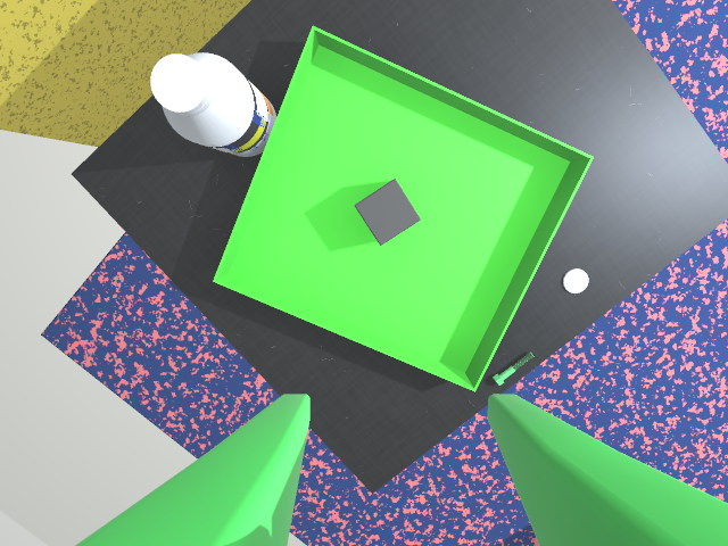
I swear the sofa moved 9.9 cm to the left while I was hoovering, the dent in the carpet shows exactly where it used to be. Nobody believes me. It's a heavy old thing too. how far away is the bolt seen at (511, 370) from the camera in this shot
41.8 cm
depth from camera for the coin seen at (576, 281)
41 cm
